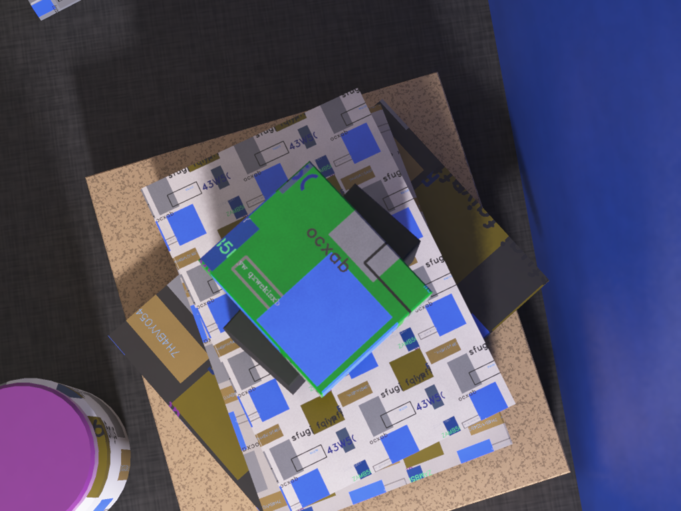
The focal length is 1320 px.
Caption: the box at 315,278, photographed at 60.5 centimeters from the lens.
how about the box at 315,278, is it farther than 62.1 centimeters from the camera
No.

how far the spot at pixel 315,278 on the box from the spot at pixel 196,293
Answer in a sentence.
The Euclidean distance from the spot at pixel 315,278 on the box to the spot at pixel 196,293 measures 11.2 centimeters.

